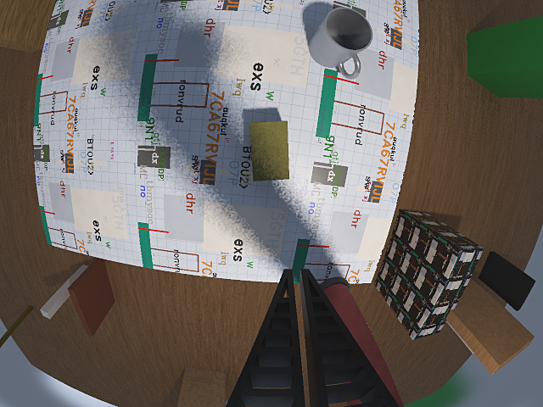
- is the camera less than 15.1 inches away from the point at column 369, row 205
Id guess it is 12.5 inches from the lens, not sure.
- no
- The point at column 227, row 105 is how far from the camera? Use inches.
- approx. 15.7 inches
